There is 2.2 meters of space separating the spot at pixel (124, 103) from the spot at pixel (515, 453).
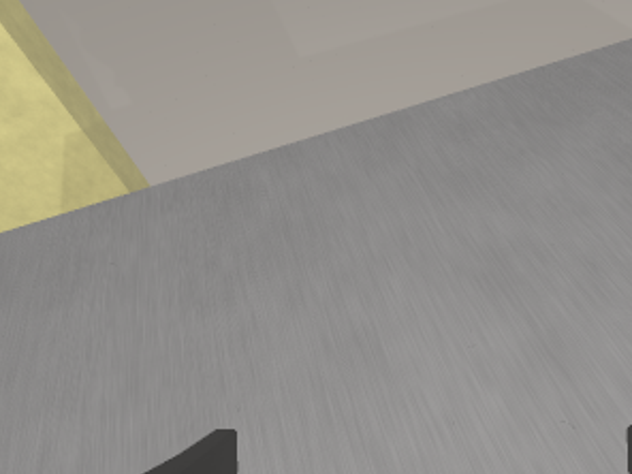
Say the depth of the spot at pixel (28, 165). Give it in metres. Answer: 1.353 meters
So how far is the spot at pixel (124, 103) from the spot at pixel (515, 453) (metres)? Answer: 2.2 meters
